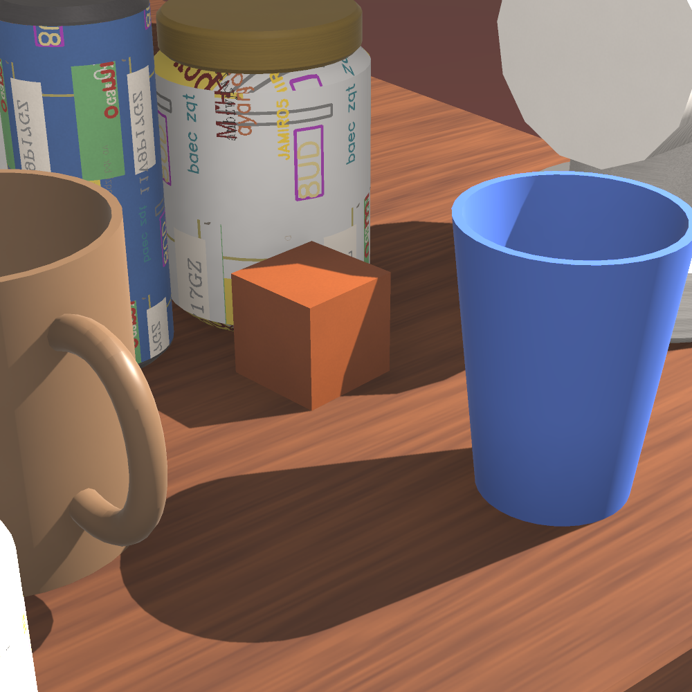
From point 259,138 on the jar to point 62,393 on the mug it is 0.15 meters.
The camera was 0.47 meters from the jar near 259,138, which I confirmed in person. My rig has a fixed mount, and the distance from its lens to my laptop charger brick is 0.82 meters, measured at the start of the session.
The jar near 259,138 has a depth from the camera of 0.47 meters.
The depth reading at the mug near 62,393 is 0.35 meters.
